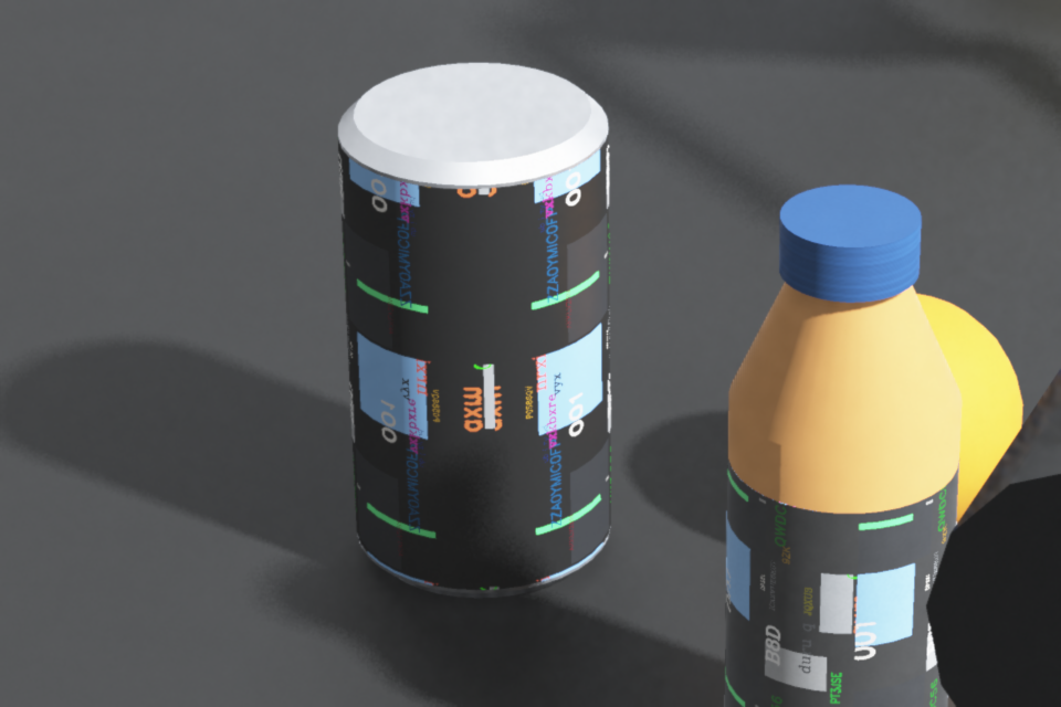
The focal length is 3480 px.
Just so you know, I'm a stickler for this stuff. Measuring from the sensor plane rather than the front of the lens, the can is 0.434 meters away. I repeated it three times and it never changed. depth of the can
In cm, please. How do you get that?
Distance from the camera = 43.4 cm, as given
There's nothing to calculate: the depth is 43.4 cm.
